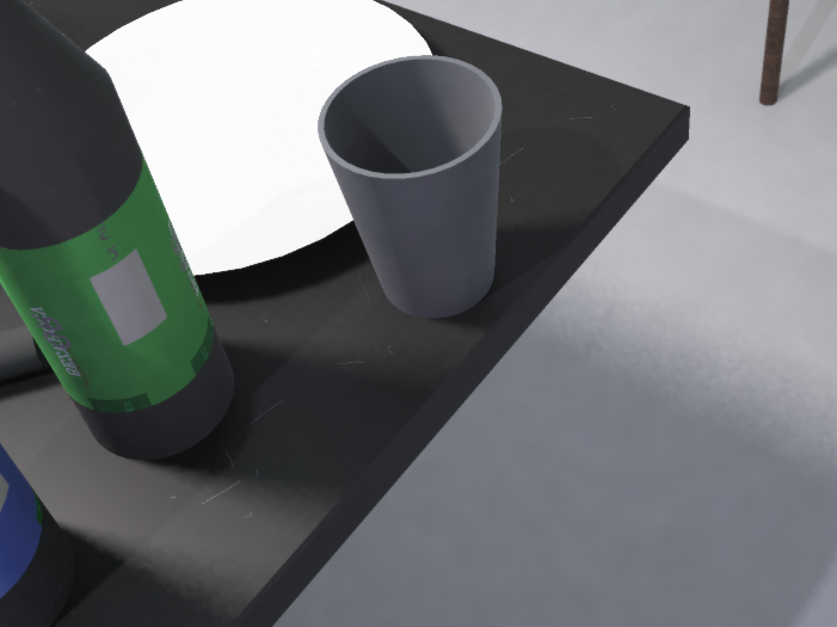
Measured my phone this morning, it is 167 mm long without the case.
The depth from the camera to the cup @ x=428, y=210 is 513 mm.
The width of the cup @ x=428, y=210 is 72 mm.
